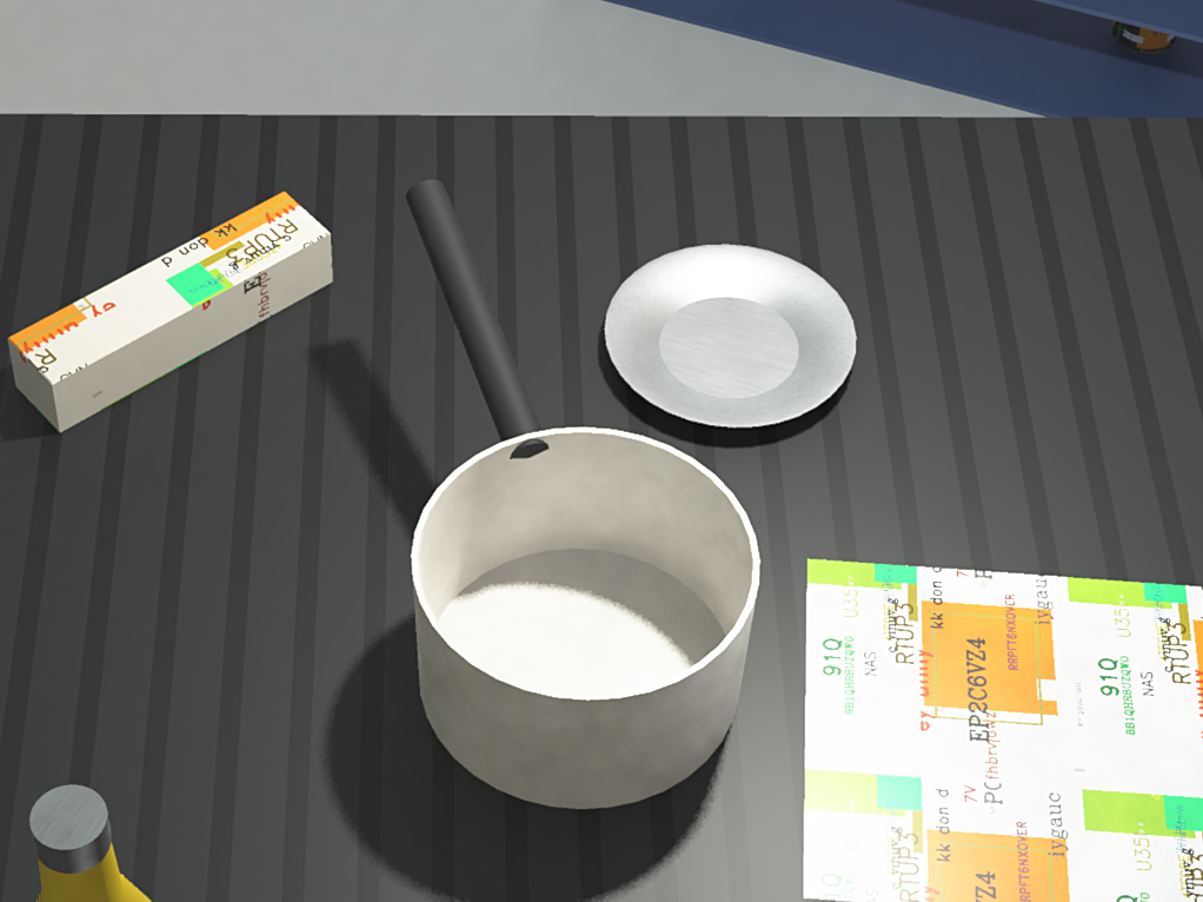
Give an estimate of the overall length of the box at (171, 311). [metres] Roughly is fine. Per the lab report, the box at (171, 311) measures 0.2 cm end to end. It looks closer to 0.2 m, so I'd double-check that 0.2 cm.
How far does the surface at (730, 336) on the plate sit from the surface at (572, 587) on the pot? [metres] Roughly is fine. 0.2 m
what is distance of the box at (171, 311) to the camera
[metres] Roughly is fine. 1.5 m
